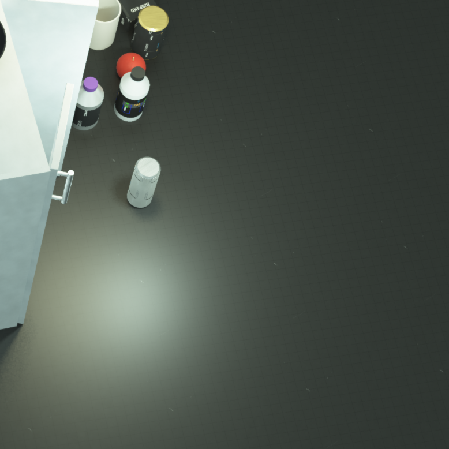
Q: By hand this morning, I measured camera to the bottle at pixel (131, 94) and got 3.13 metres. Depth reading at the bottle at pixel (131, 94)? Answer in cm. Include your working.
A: Distance from the camera = 313.0 cm (given)
So the depth is 313.0 cm.
